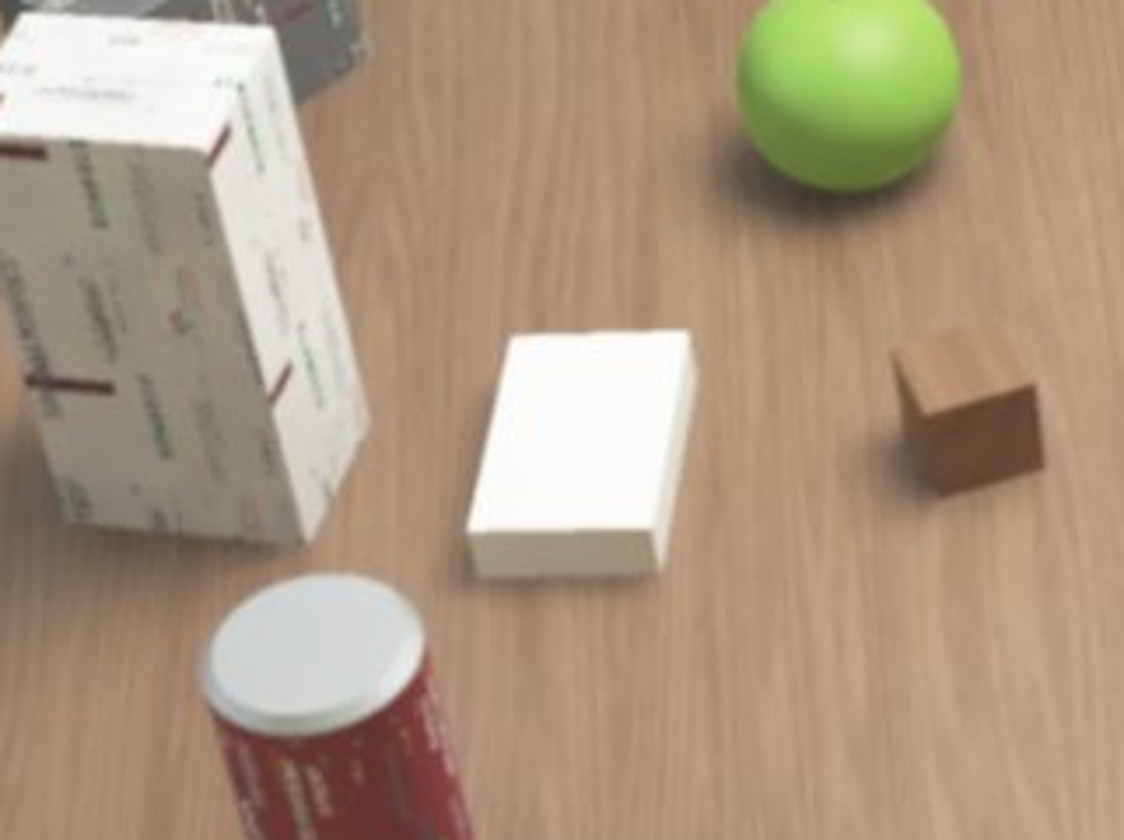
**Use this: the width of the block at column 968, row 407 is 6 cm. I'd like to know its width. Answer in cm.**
6 cm.

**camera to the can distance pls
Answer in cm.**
About 178 cm.

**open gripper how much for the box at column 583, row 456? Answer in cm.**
About 9 cm.

